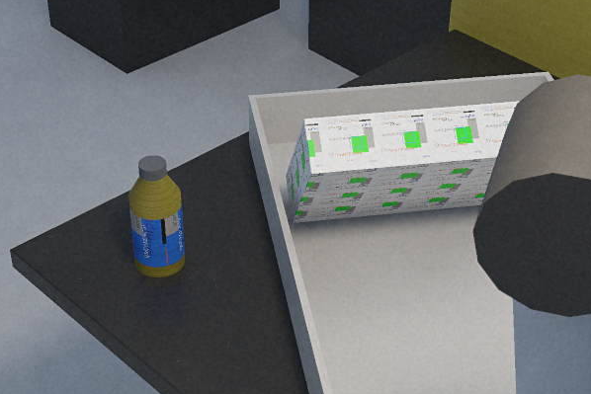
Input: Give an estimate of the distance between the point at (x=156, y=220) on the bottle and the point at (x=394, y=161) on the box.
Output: about 0.27 metres
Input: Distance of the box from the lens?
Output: about 1.23 metres
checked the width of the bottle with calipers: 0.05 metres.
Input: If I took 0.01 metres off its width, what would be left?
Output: 0.04 metres
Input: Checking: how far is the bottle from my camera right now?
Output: about 1.17 metres
